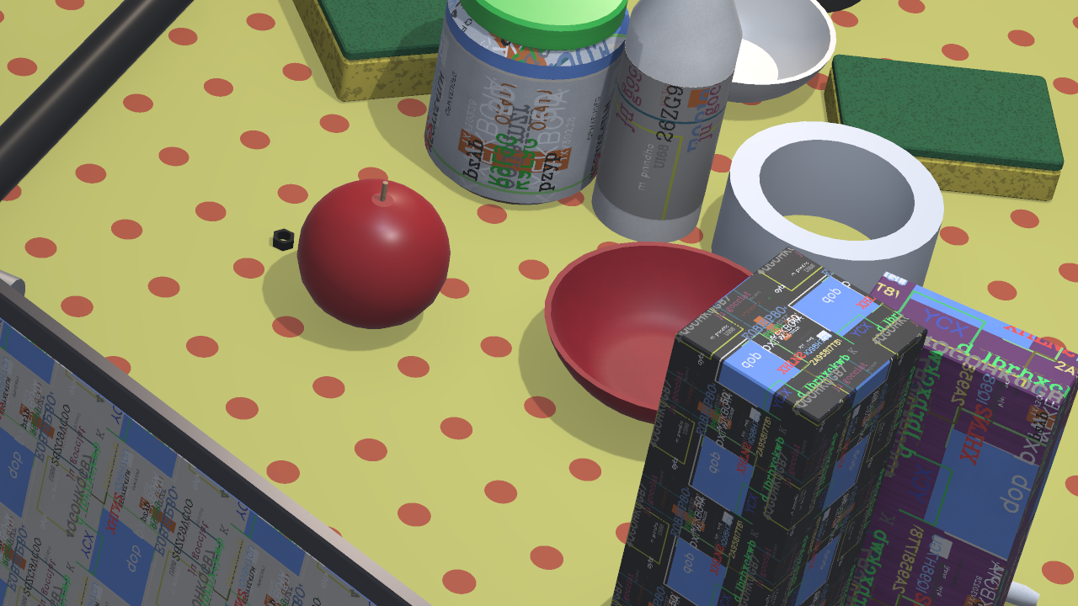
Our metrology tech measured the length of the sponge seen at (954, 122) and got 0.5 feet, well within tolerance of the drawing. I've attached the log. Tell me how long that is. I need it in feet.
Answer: 0.5 feet
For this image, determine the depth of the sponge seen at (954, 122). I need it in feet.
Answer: 7.7 feet
